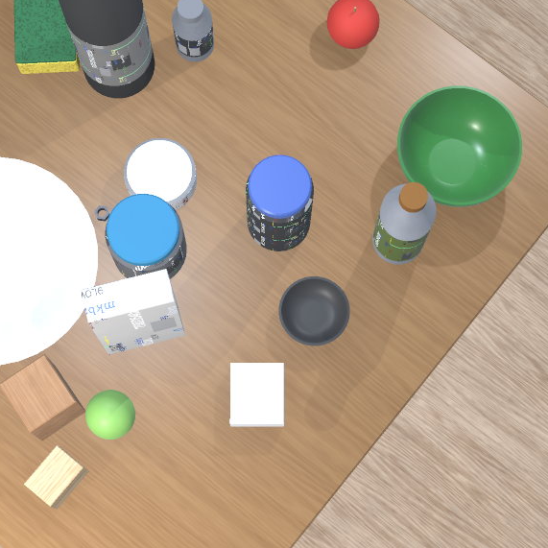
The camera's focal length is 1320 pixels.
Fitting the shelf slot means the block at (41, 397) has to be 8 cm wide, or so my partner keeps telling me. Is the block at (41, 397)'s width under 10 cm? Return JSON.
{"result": true}
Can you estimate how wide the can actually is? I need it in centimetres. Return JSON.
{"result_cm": 9}
